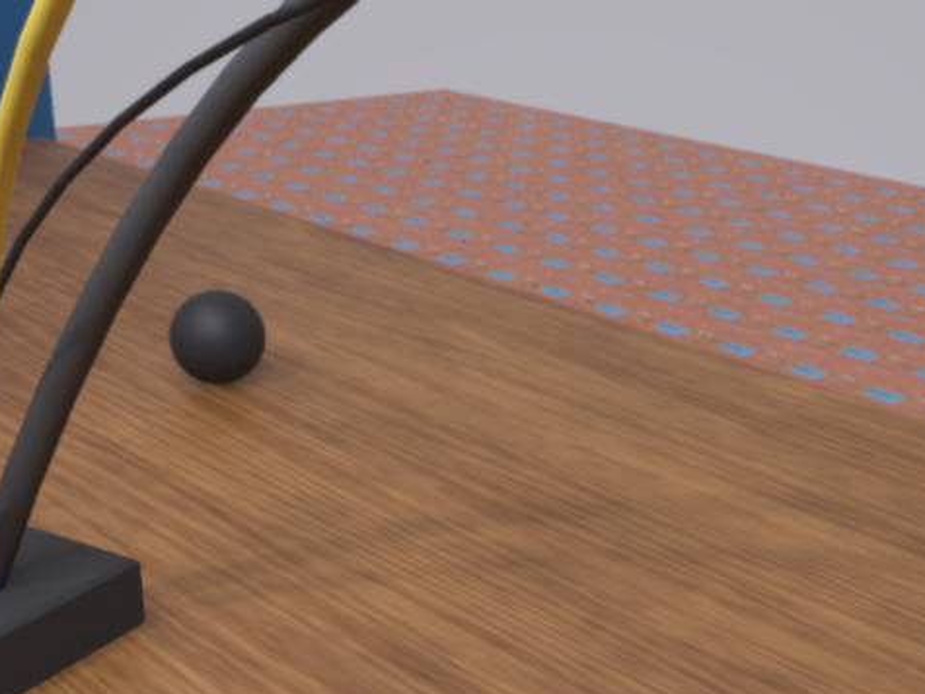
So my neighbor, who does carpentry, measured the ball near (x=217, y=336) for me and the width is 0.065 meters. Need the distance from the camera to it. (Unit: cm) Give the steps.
Physical span = 6.5 cm (your figure)
Edge pixels: (184, 303), (250, 369)
Span in the image = sqrt((250 - 184)^2 + (369 - 303)^2) = 93 px
Focal length: about 1470 px
Depth = focal length * physical span / span in the image = 1470 * 6.5 / 93 = 102.7 cm
